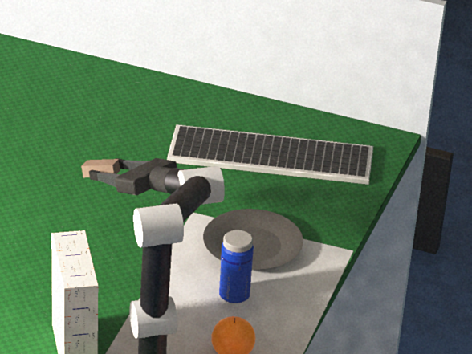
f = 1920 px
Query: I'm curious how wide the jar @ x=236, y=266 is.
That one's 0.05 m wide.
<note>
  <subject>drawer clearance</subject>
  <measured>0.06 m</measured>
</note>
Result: 0.05 m
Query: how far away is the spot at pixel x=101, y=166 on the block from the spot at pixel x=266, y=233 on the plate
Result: About 0.34 m
